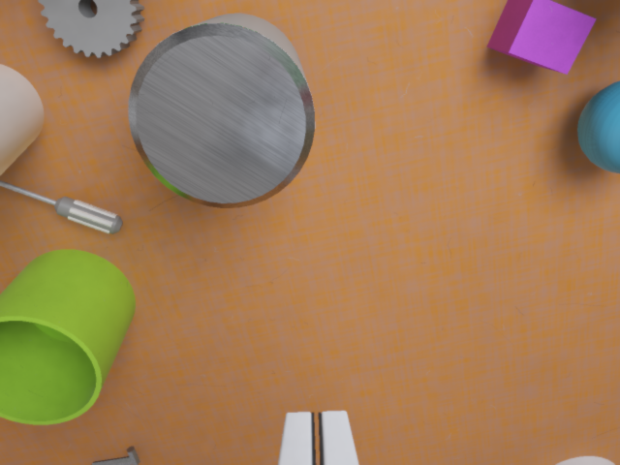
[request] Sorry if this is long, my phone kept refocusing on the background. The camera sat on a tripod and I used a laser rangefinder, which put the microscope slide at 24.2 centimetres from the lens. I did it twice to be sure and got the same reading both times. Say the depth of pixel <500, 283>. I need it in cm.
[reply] 36.6 centimetres
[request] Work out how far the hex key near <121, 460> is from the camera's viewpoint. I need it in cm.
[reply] 41.7 centimetres
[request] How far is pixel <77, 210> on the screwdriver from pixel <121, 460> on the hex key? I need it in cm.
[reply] 23.5 centimetres
